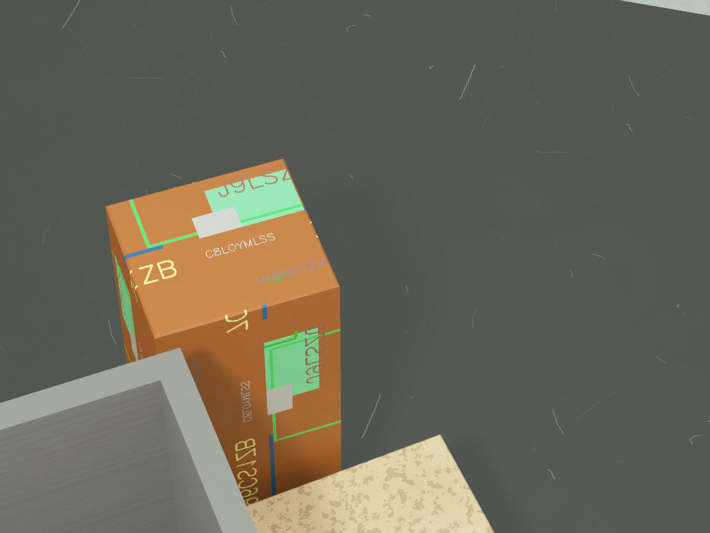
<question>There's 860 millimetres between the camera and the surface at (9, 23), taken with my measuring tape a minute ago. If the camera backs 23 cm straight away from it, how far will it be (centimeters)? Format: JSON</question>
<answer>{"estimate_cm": 109}</answer>
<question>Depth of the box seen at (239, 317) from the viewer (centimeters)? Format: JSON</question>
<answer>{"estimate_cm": 59.6}</answer>
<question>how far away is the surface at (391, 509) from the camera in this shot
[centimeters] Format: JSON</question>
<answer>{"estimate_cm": 65.5}</answer>
